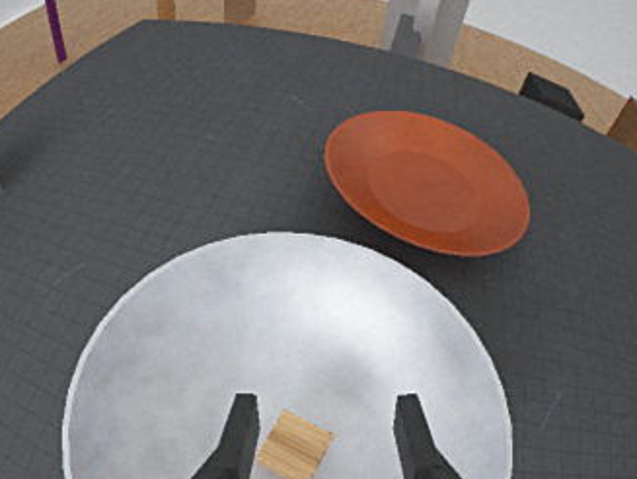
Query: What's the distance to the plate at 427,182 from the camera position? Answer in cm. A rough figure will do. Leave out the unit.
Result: 32
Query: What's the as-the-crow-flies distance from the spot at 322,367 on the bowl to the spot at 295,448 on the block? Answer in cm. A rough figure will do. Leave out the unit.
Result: 6
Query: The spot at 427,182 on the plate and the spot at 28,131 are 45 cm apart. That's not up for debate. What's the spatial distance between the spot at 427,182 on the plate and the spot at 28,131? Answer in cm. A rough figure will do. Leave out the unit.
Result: 45
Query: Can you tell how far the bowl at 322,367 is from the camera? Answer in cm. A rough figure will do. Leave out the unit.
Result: 22
